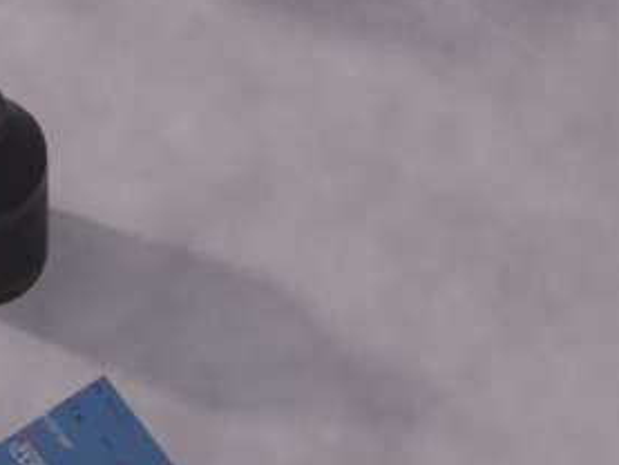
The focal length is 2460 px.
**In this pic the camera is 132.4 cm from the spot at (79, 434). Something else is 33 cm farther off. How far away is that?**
165.4 cm

